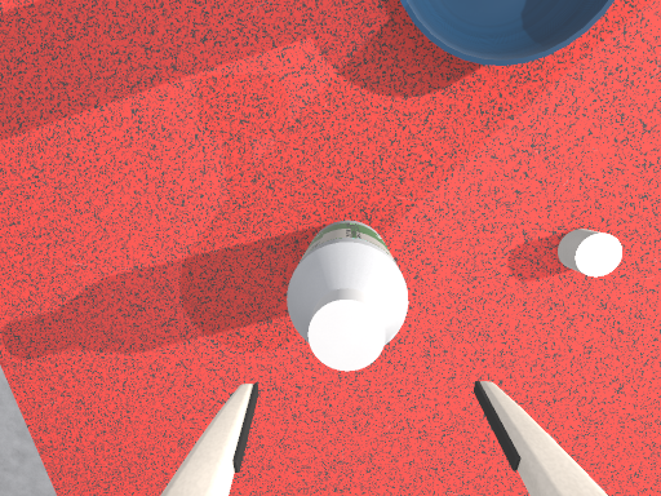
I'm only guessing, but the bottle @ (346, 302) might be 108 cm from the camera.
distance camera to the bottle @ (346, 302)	13 cm.
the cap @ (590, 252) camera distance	22 cm.
